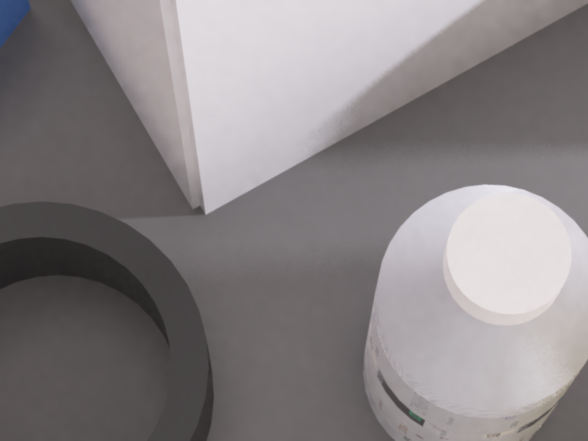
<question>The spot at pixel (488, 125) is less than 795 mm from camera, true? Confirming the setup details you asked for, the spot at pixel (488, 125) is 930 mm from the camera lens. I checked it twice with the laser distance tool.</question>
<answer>nope</answer>
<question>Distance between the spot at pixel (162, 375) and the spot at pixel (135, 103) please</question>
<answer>116 mm</answer>
